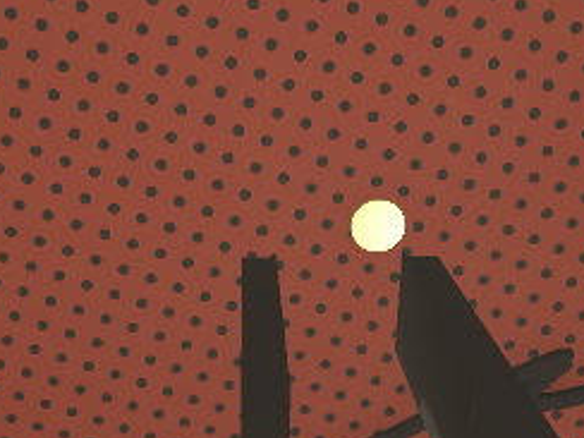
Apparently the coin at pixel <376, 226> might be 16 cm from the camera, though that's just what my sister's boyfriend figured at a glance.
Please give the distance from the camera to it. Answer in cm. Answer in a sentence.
The range from the camera to the coin at pixel <376, 226> is 22.6 cm.
